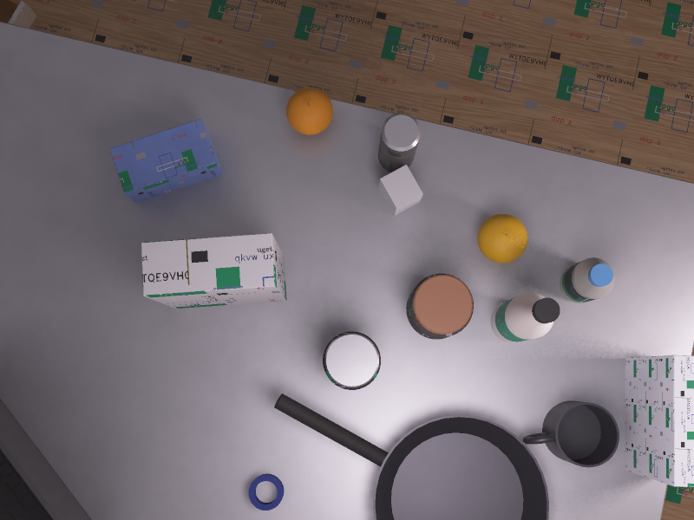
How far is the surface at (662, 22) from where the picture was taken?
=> 2.173 m
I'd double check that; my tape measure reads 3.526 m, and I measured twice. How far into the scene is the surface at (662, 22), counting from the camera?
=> 3.526 m
